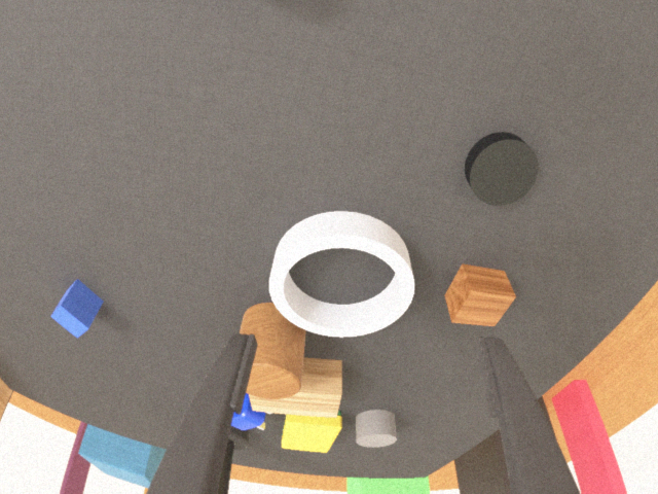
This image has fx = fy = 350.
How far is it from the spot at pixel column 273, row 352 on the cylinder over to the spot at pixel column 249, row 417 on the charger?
Estimated: 16.4cm.
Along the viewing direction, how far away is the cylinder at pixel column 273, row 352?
23.6cm from the camera.
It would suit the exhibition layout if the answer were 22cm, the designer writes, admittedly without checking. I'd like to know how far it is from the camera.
23.6cm.
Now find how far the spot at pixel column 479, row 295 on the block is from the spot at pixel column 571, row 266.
Somewhere around 9.5cm.
